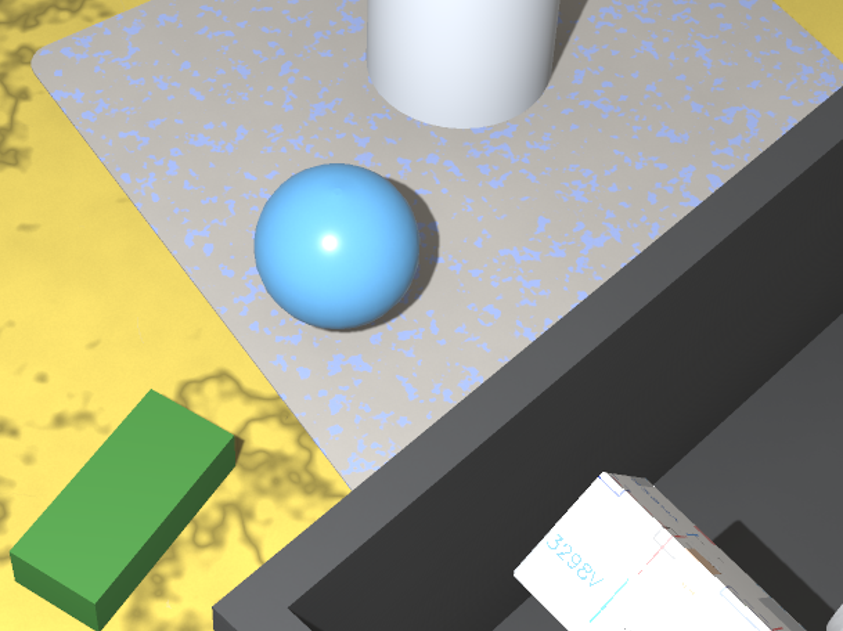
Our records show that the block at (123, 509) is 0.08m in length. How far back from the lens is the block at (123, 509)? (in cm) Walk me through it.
True size = 8.0 cm (from the question)
Endpoints: (47, 600), (198, 416)
Apparent size = √((198 - 47)² + (600 - 416)²) = 238 px
Focal length ≈ 2140 px
Depth = focal length · true size / apparent size = 2140 · 8.0 / 238 = 71.9 cm
